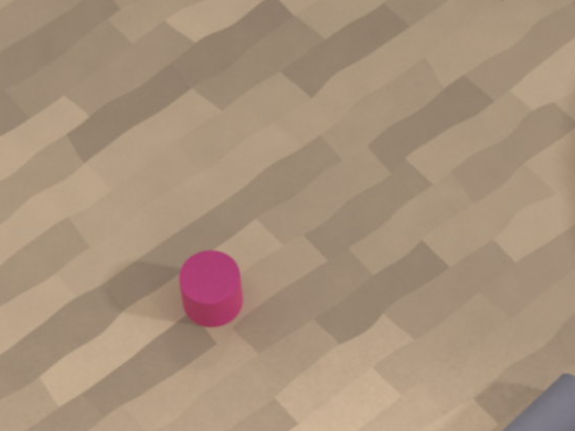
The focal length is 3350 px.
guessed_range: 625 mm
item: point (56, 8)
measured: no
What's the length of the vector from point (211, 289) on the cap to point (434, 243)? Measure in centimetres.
5.9 centimeters.
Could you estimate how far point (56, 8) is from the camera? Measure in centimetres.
87.3 centimeters.
